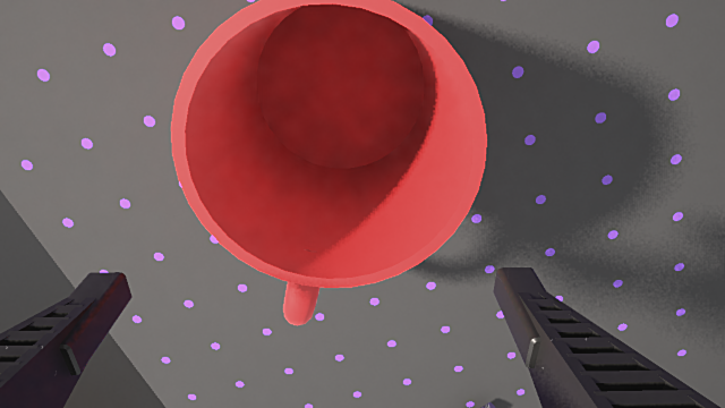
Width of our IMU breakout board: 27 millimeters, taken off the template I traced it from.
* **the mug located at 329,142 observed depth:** 185 millimeters
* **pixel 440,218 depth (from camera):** 116 millimeters
